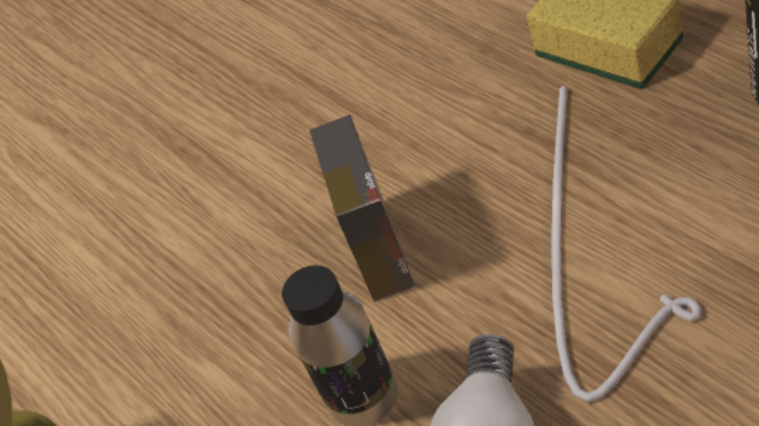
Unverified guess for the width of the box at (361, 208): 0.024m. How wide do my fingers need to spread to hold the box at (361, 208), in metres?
0.028 m
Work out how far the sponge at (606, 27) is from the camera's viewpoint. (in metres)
0.838 m
